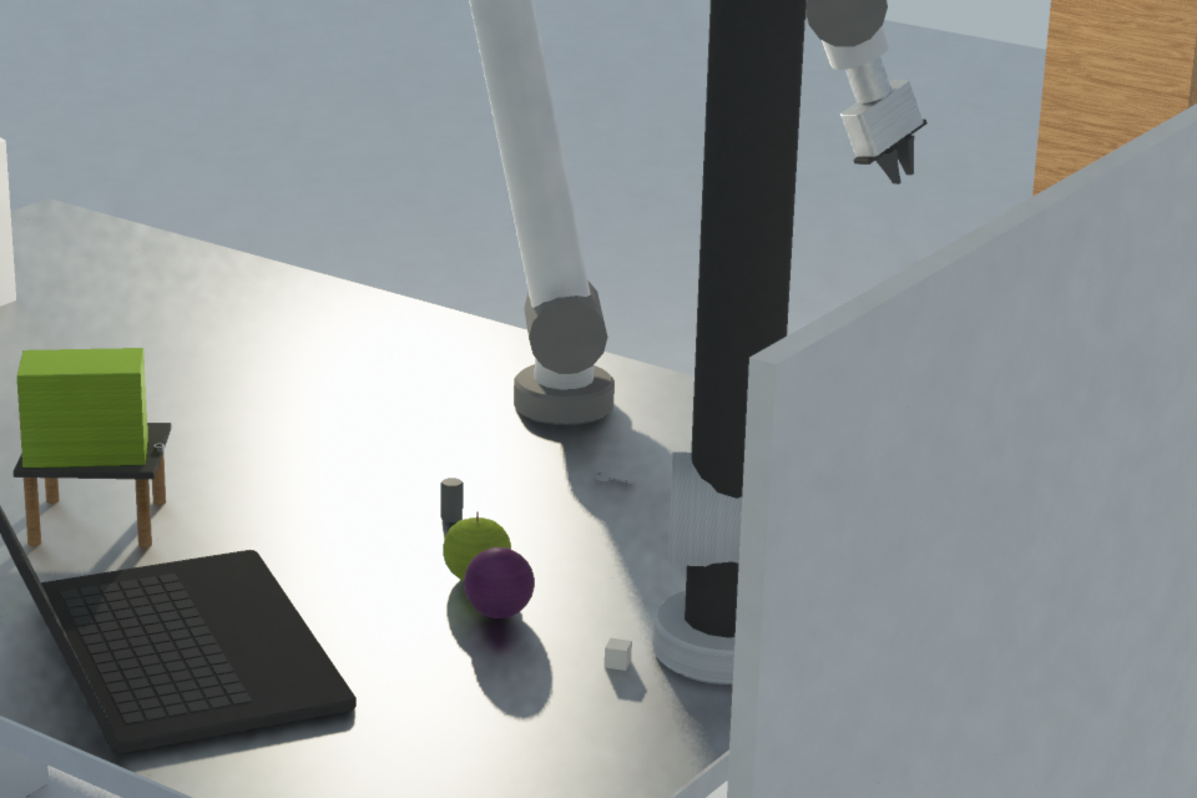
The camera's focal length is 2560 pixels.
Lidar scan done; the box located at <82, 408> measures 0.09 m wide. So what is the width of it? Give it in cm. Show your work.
Real size = 9.0 cm (given)
There's nothing to calculate: the width is 9.0 cm.
